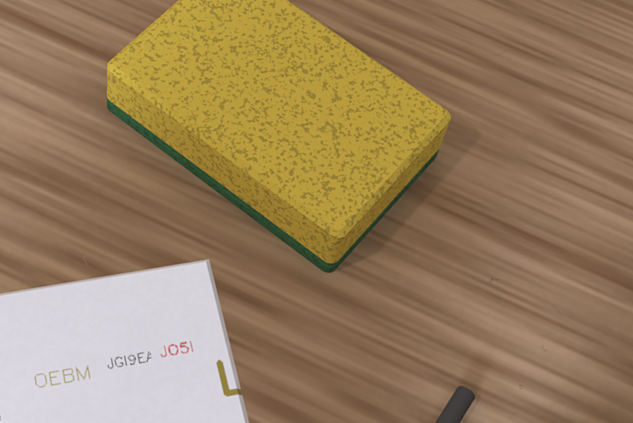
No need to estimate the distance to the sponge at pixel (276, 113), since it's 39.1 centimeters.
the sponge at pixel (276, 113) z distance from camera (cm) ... 39.1
